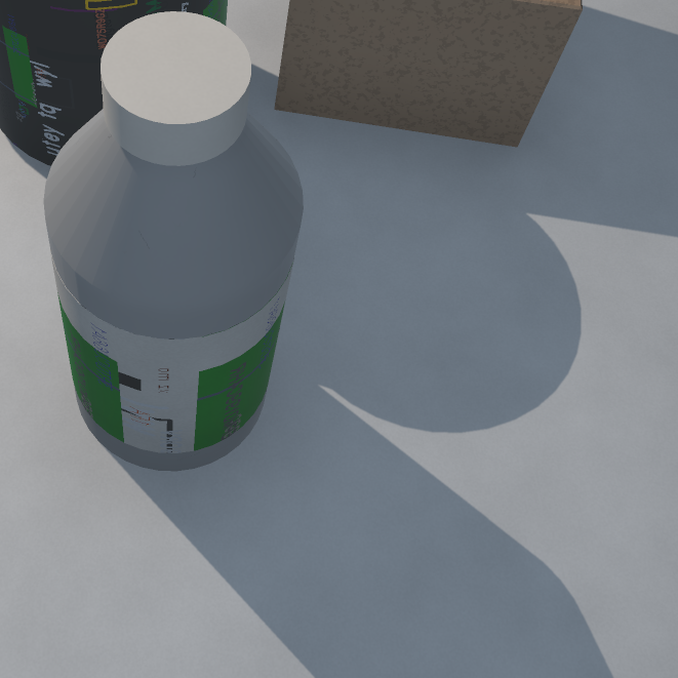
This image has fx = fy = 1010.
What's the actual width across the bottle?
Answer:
57 mm
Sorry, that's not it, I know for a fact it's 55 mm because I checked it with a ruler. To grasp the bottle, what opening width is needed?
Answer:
55 mm
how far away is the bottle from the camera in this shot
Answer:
206 mm
